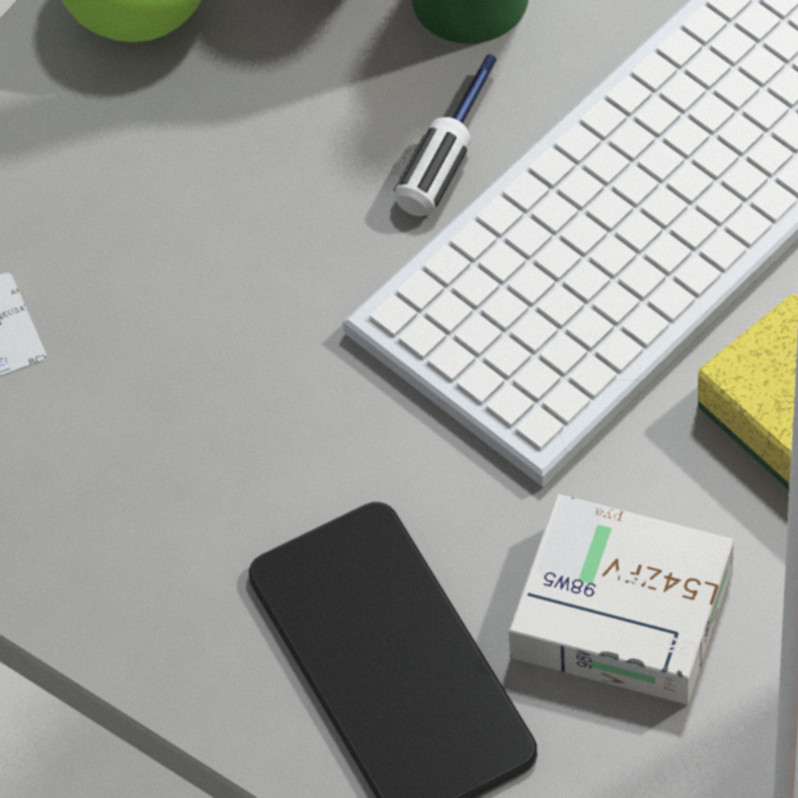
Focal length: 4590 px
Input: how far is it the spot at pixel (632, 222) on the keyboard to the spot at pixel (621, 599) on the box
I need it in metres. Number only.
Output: 0.21
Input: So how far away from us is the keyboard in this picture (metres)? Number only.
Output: 2.24
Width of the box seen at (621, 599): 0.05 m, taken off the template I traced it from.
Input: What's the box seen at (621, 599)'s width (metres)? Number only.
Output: 0.05
